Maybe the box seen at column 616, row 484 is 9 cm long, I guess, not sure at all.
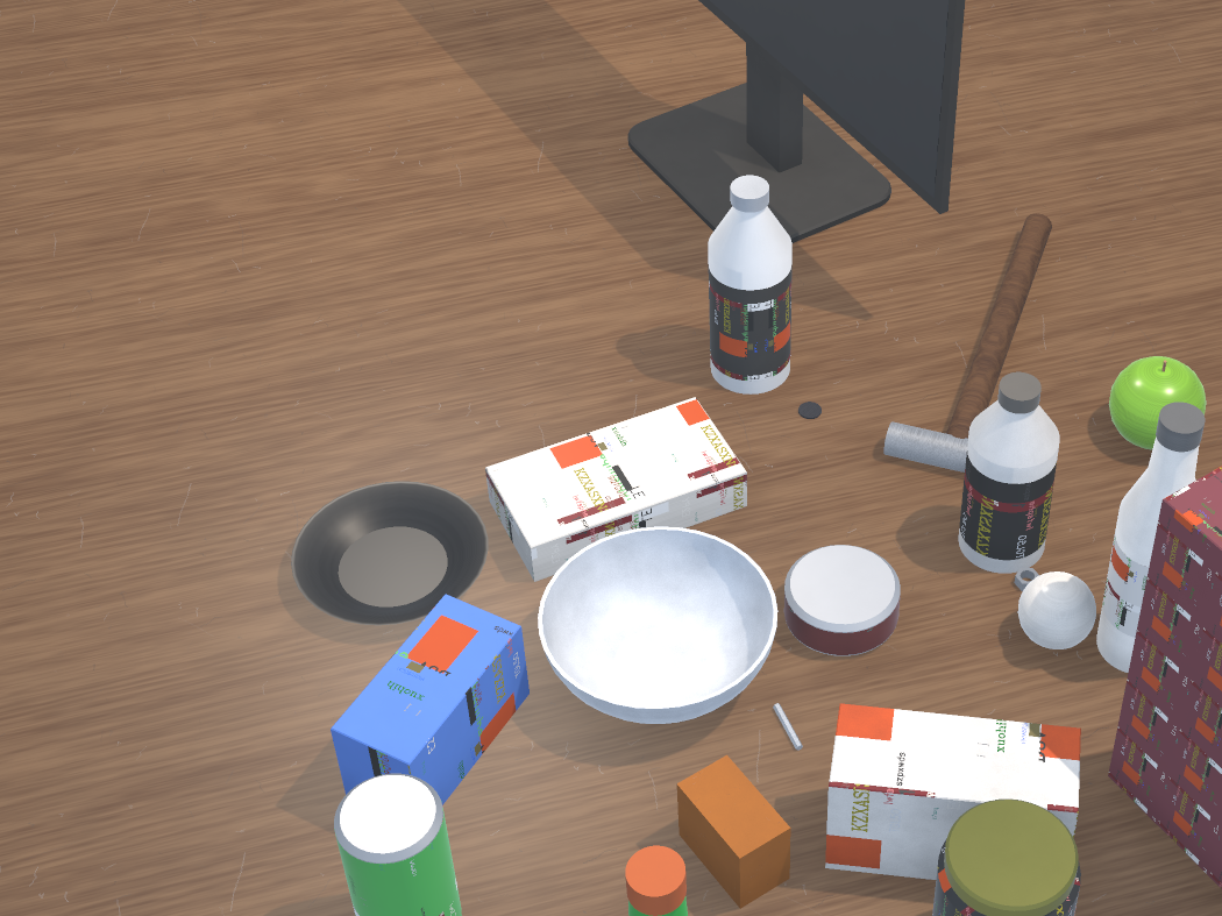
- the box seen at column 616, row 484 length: 18 cm
